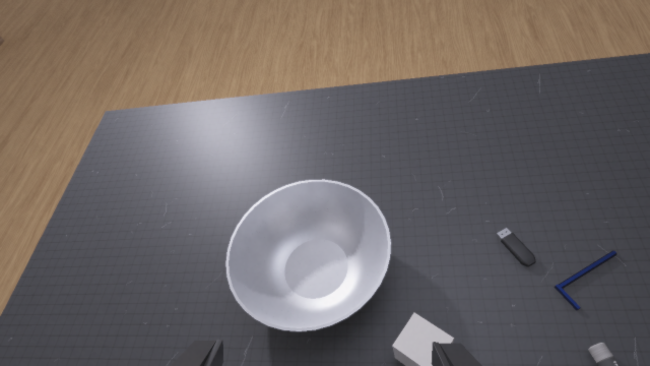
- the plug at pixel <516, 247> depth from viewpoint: 0.487 m
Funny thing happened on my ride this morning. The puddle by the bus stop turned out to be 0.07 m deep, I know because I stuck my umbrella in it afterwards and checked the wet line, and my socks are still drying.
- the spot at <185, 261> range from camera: 0.571 m
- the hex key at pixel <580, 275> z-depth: 0.459 m
